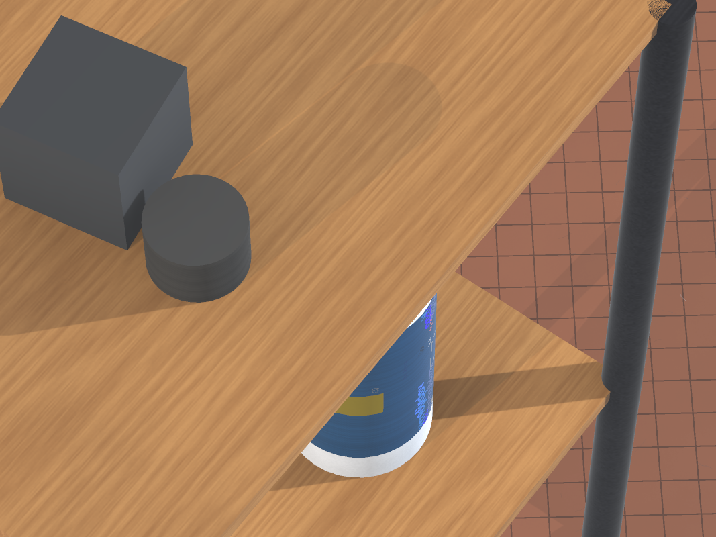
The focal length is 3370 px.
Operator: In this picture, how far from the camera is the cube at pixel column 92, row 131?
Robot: approx. 0.931 m
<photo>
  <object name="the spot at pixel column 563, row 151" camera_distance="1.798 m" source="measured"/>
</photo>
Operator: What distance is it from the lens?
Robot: 1.798 m
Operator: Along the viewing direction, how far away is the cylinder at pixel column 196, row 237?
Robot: approx. 0.937 m
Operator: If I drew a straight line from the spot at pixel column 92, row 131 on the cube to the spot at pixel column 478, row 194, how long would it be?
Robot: approx. 0.115 m
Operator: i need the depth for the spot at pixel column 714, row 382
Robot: approx. 1.726 m
